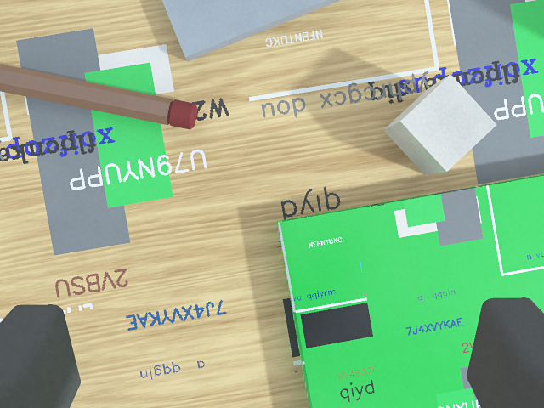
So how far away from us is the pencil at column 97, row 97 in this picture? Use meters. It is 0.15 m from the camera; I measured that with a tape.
0.15 m
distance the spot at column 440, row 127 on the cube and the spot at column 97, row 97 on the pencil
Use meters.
0.101 m
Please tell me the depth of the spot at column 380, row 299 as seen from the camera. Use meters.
0.152 m
